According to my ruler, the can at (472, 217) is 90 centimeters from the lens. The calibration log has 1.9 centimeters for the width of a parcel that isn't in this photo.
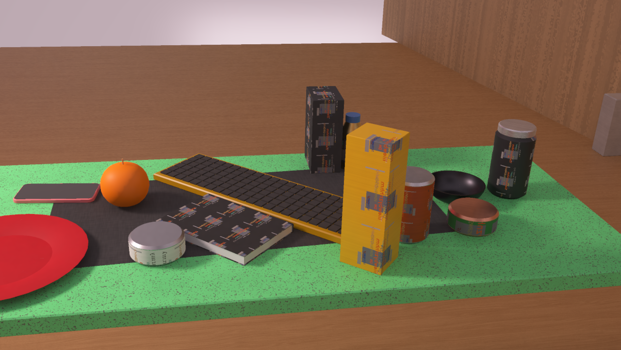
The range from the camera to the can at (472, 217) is 90 centimeters.
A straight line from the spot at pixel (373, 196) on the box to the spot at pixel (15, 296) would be 43.9 centimeters long.
